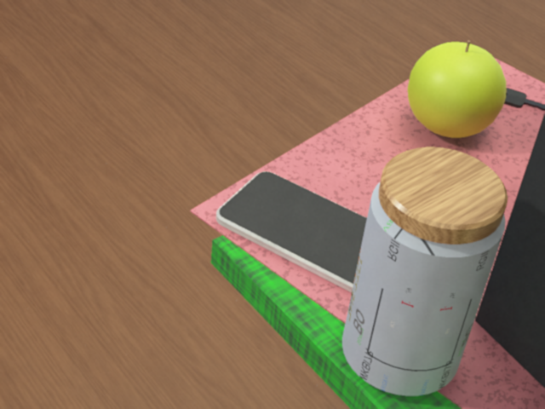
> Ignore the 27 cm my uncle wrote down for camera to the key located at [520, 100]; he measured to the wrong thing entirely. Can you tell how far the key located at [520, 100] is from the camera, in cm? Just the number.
89.4
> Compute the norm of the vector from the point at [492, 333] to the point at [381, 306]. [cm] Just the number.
12.9
